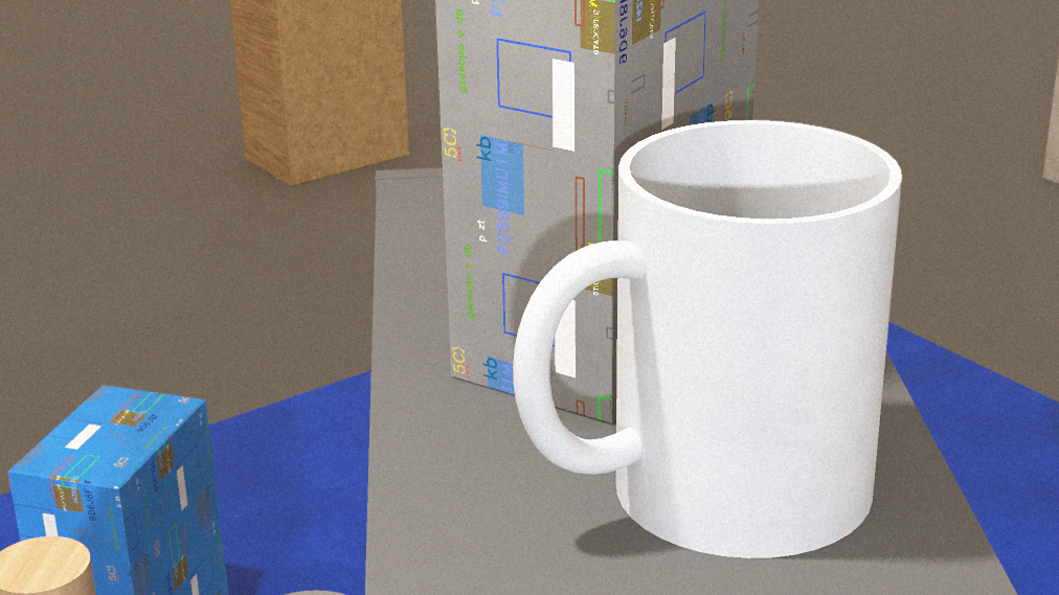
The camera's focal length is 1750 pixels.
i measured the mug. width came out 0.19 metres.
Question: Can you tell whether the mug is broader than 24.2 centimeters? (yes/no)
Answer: No.

